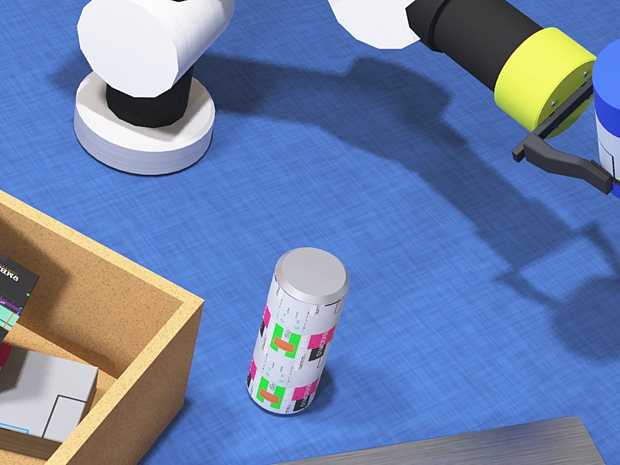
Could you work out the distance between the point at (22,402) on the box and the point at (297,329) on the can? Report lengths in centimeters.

Around 20 cm.

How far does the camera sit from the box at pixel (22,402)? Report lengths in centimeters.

The camera is 91 cm from the box at pixel (22,402).

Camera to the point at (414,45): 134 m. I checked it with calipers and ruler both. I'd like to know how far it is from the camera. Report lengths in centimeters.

134 m can't be right. It looks like about 134 cm.

